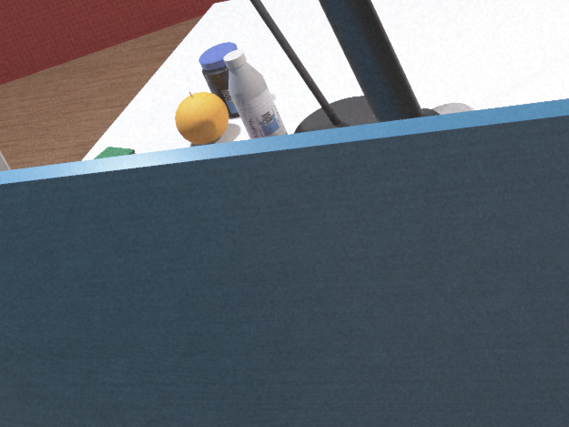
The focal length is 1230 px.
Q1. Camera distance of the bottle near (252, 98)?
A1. Approx. 1716 mm.

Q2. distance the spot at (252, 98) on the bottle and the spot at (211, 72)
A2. Approx. 175 mm.

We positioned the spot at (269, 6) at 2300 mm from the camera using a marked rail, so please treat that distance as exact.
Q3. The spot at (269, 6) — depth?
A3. 2300 mm.

